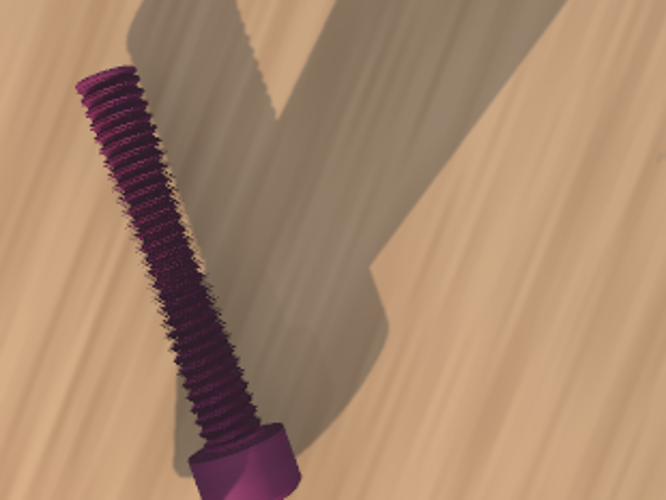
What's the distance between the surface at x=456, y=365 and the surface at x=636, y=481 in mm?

27

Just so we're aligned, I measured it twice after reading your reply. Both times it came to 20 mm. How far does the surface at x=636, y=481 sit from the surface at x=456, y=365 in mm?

20

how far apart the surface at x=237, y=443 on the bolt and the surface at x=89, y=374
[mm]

17

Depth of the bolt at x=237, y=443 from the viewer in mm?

94

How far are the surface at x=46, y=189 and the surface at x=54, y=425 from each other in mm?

22

